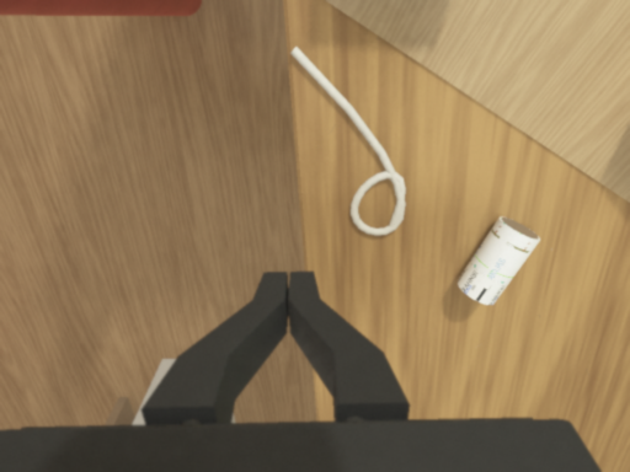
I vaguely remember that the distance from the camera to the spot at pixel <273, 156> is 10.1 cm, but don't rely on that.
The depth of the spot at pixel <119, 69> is 107 cm.
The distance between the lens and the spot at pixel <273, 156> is 116.7 cm.
